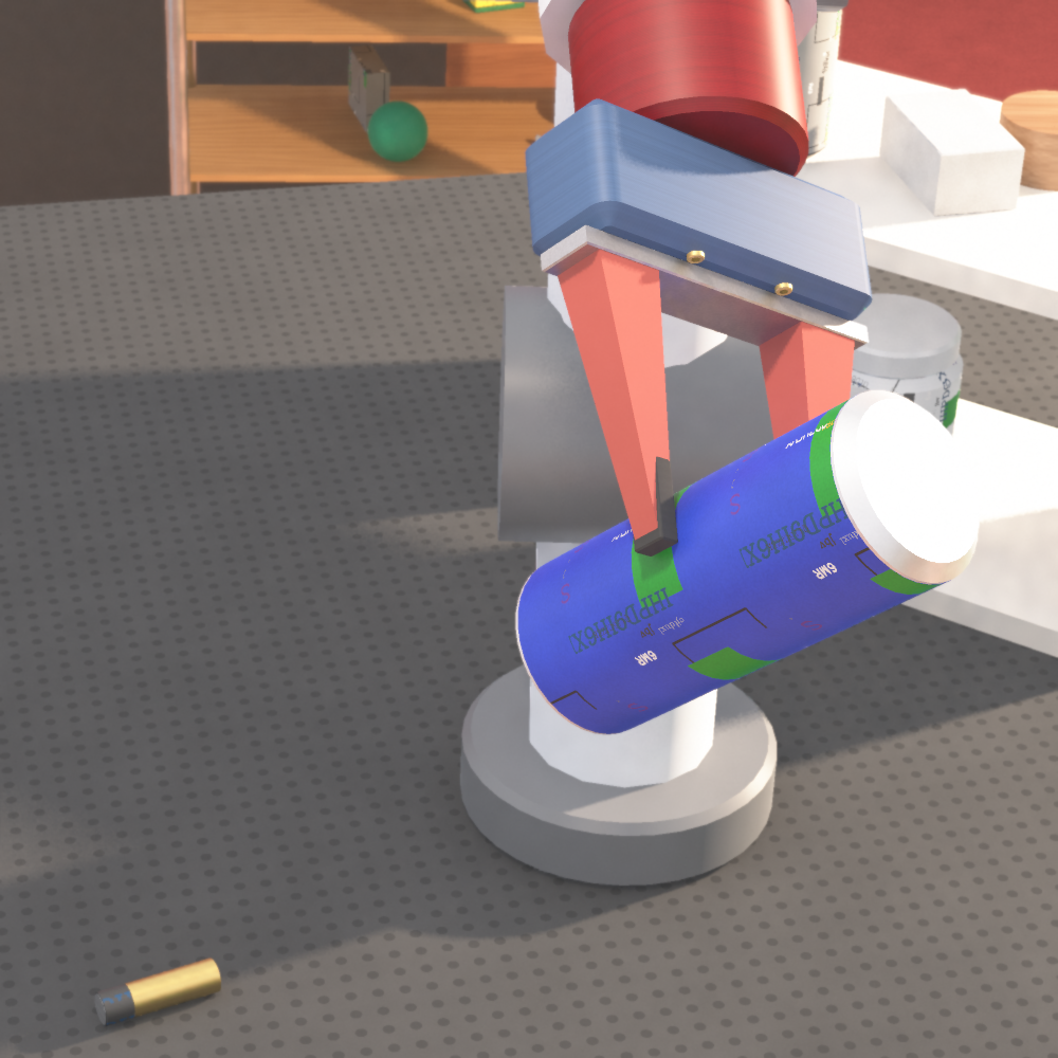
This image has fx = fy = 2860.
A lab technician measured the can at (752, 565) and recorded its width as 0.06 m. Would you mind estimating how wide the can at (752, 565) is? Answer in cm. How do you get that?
Physical span = 6.0 cm (as stated)
There's nothing to calculate: the width is 6.0 cm.
